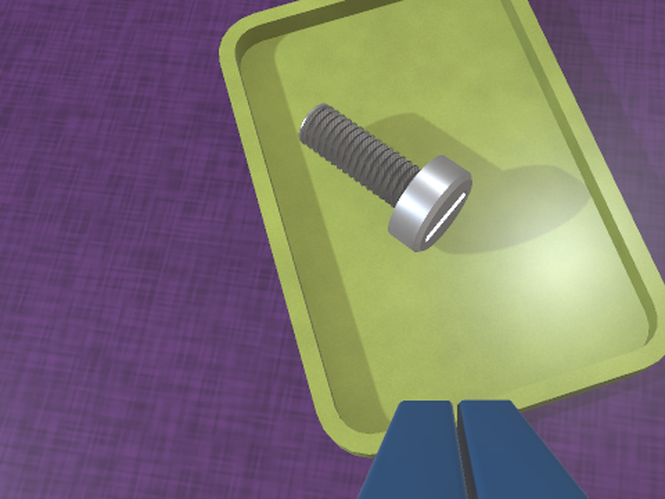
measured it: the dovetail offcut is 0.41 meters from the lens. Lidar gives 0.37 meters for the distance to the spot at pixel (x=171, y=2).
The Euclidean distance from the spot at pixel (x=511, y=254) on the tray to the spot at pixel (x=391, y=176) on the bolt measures 0.06 meters.
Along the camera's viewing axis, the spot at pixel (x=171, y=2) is 0.37 meters out.
